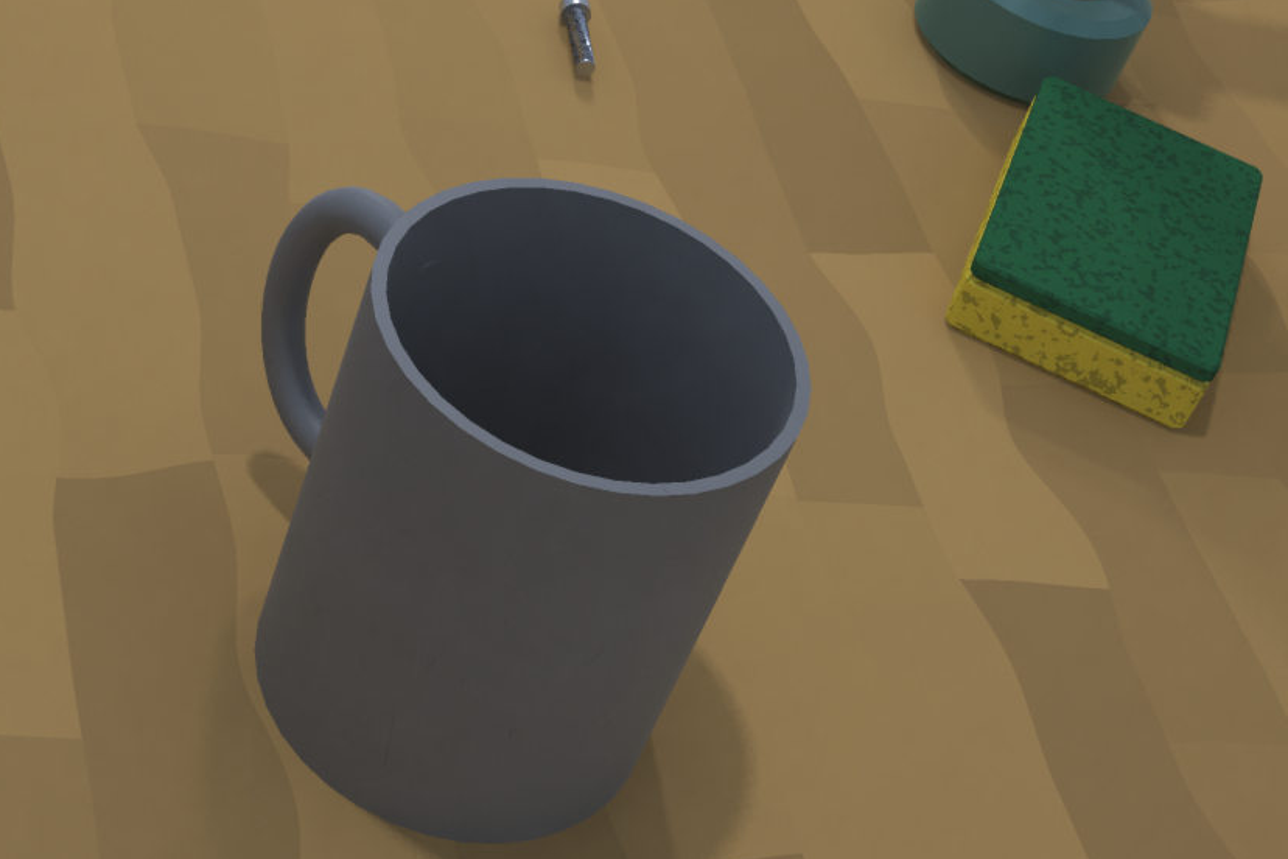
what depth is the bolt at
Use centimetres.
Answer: 74.5 cm
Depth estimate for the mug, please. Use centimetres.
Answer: 46.9 cm
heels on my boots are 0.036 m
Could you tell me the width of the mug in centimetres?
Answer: 9.6 cm
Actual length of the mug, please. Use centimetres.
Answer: 13.7 cm
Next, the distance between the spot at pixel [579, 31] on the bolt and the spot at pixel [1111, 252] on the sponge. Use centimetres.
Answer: 16.8 cm
